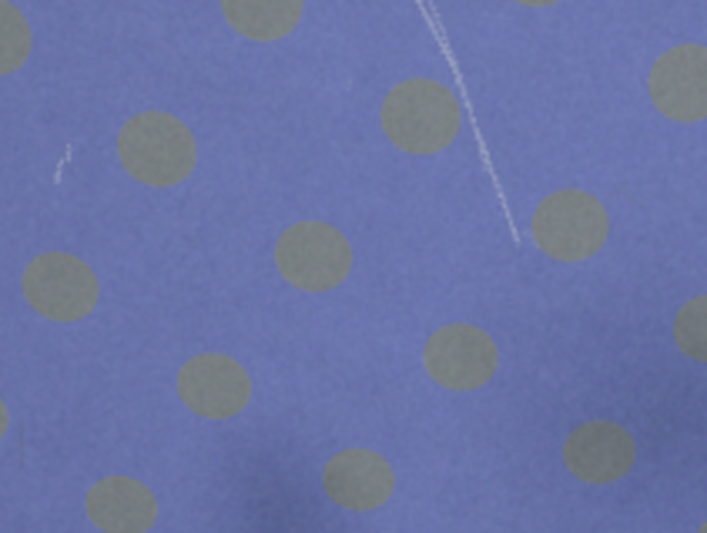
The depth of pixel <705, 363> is 7 inches.
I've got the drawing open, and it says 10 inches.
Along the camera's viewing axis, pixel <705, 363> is 10 inches out.
